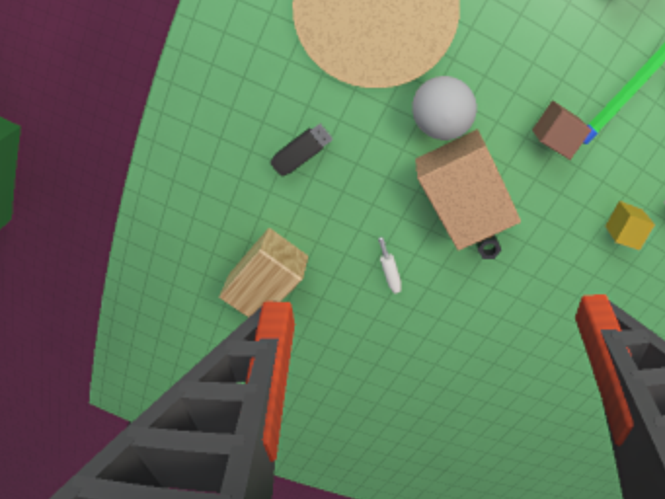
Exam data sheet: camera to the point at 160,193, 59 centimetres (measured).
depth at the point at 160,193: 59 centimetres
